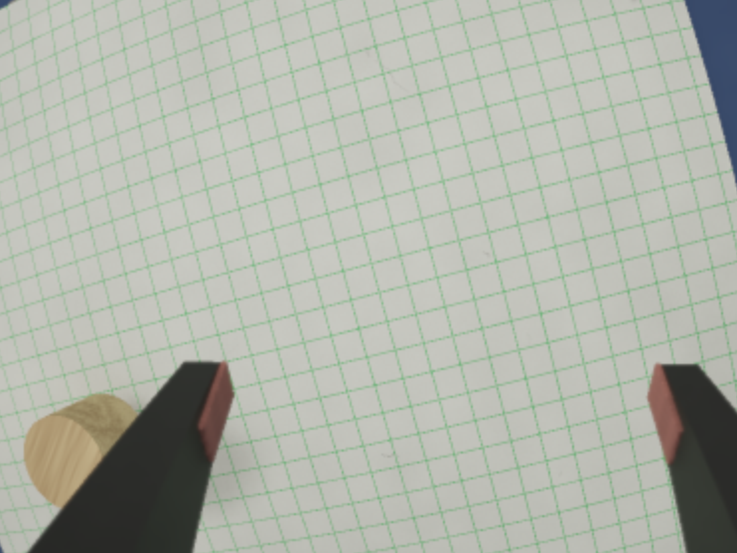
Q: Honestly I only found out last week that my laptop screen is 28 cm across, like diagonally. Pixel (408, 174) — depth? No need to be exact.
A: Measured from the camera, pixel (408, 174) is 20 cm away.
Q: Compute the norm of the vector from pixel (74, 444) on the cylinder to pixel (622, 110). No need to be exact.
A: Between pixel (74, 444) on the cylinder and pixel (622, 110), the distance is 18 cm.
